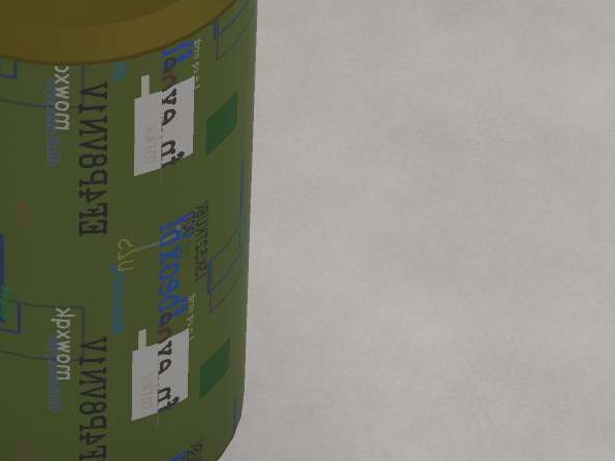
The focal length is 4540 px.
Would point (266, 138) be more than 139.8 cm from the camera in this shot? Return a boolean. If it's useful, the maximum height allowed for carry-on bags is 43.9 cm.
false

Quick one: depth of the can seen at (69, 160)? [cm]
around 77.5 cm

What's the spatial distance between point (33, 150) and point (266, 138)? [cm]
around 15.2 cm

